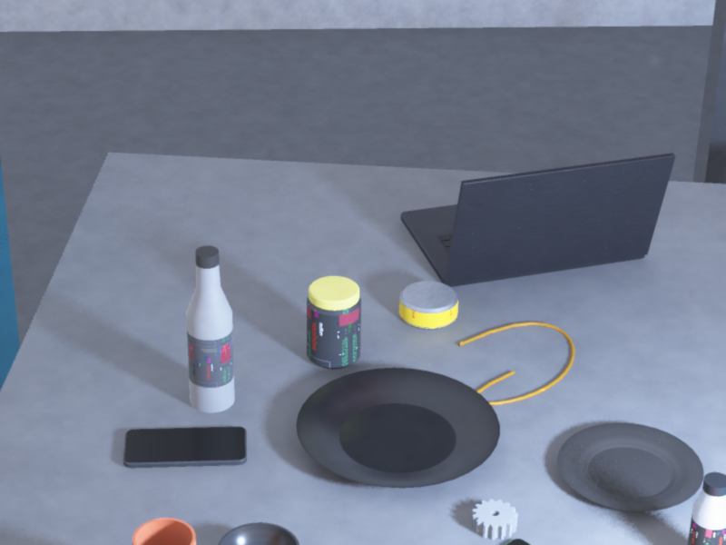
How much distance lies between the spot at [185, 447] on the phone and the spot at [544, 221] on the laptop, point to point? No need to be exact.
Around 0.7 m.
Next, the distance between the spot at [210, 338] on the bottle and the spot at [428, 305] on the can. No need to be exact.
Around 0.4 m.
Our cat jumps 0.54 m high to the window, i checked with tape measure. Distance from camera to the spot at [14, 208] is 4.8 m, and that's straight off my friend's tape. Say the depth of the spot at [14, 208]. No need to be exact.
4.8 m.
